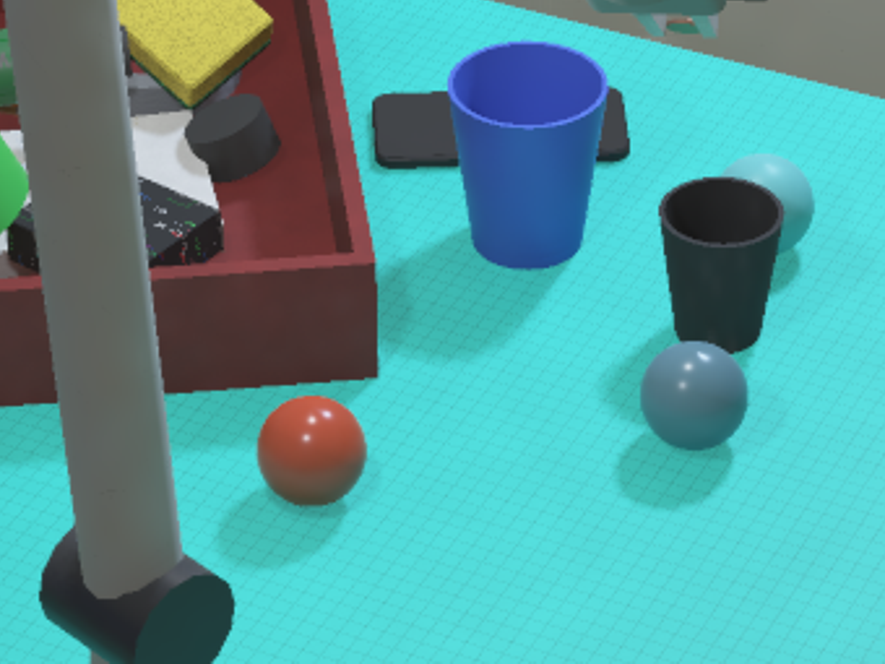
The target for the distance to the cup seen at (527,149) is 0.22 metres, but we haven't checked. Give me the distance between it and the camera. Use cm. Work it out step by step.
Real size: about 7.3 cm
Edges: (459, 156), (594, 156)
Size in pixels = 594 - 459 = 135 px
Focal length: about 4650 px
Distance from the camera = focal length * real size / size in pixels = 4650 * 7.3 / 135 = 251.4 cm
